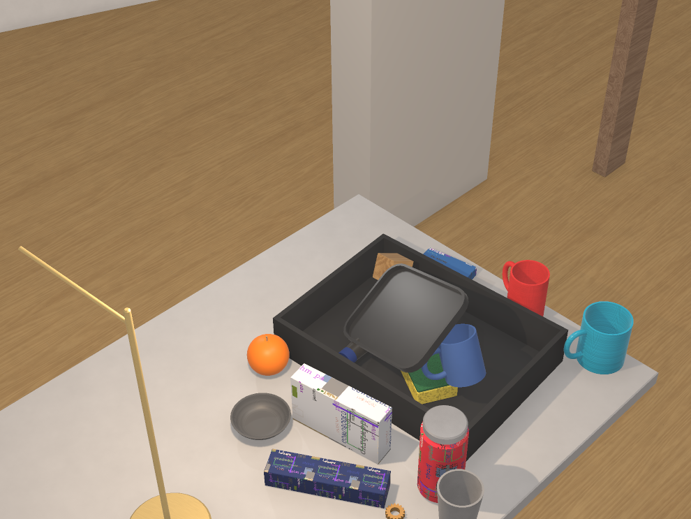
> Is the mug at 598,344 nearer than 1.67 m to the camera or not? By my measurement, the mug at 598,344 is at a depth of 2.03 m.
no
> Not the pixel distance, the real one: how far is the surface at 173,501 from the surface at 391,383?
0.49 m
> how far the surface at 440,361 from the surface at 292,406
0.3 m
